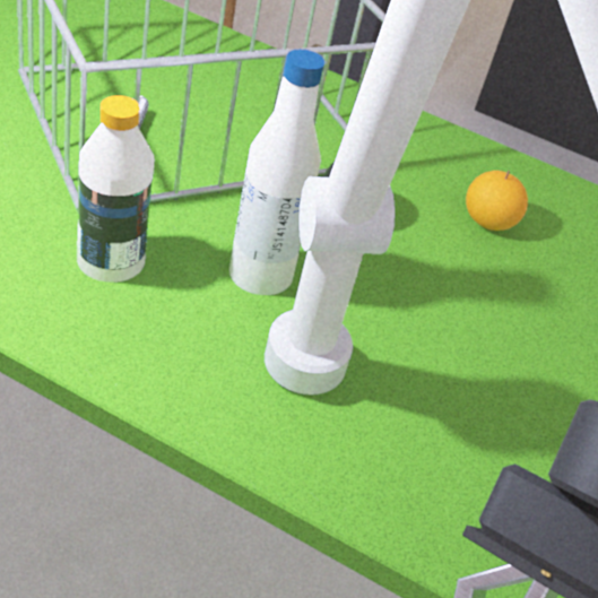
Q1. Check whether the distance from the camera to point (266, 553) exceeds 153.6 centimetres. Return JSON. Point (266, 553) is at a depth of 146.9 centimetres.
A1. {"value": false}

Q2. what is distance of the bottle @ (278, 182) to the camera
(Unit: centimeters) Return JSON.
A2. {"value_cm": 63.1}

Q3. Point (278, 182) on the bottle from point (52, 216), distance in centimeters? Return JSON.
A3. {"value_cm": 21.9}

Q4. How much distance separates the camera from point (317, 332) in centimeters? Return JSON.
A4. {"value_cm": 61.9}

